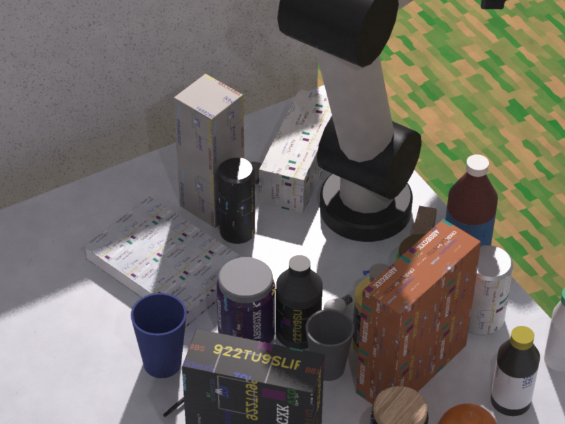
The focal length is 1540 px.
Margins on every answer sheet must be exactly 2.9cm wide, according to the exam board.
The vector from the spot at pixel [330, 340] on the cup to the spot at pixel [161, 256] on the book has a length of 29cm.
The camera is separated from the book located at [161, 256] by 223cm.
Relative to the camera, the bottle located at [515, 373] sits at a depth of 200cm.
